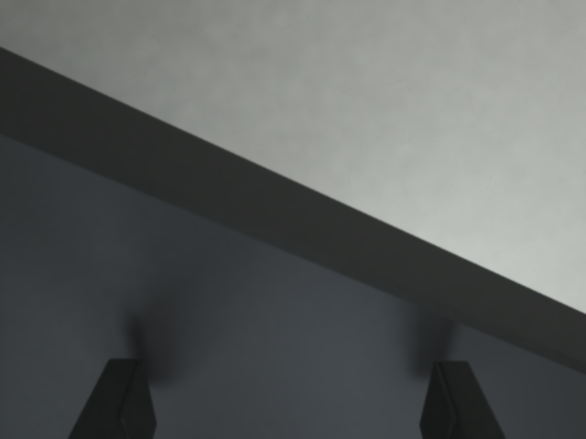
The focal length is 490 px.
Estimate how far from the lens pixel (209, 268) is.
0.099 m
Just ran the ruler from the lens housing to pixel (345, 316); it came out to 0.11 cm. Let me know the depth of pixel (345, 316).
0.11 cm can't be right. It looks like about 0.106 m.
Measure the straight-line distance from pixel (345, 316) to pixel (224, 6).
0.811 m
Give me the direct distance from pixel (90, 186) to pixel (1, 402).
0.071 m
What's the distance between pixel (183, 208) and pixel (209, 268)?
0.015 m
